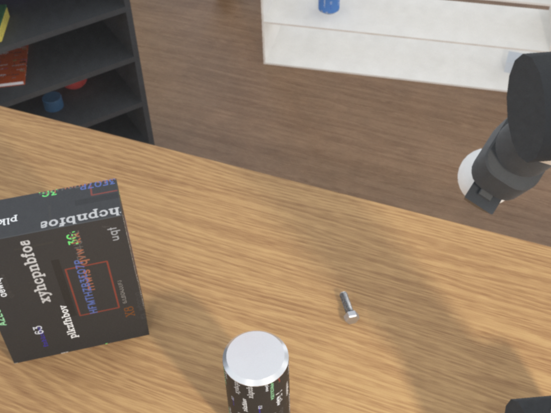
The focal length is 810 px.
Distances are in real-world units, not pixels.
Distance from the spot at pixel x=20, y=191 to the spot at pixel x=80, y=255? 13.8 inches or so.
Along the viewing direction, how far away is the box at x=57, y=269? The depth is 33.9 inches.
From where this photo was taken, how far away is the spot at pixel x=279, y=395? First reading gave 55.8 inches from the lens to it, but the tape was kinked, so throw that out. Roughly 32.2 inches from the viewpoint.
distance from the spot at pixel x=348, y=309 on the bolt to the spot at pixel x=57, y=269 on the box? roughly 13.6 inches
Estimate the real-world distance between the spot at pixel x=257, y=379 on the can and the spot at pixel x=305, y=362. Looks like 6.5 inches.
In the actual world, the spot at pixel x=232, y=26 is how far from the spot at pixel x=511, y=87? approx 85.3 inches
